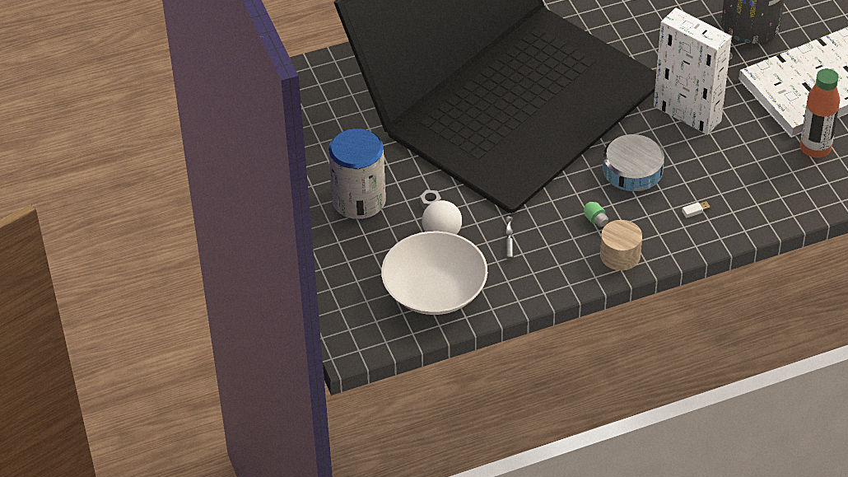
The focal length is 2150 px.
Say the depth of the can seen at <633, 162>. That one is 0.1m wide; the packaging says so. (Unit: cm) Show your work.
Physical span ≈ 10.0 cm, as given
Edge pixels: (603, 160), (662, 165)
Span in pixels = sqrt((662 - 603)^2 + (165 - 160)^2) = 59 px
Distance from the camera = focal length * physical span / span in pixels = 2150 * 10.0 / 59 = 364.4 cm
